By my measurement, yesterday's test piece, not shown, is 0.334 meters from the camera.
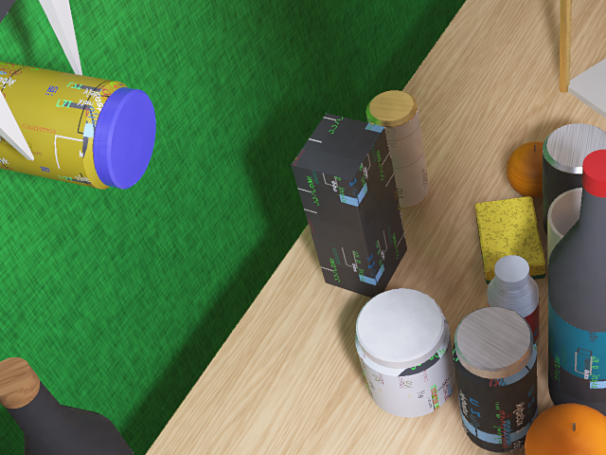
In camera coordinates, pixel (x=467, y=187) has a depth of 1.079 meters.
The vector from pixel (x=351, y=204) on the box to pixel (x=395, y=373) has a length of 0.159 meters.
